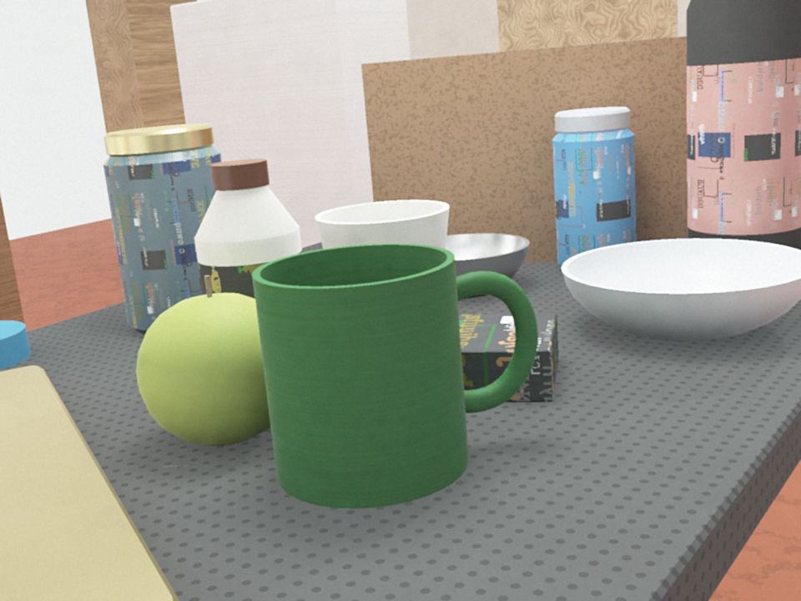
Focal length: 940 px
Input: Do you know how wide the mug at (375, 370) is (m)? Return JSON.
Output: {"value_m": 0.117}
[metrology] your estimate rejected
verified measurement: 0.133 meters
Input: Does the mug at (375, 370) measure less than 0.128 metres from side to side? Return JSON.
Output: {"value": false}
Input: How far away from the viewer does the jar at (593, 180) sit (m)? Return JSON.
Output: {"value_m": 0.783}
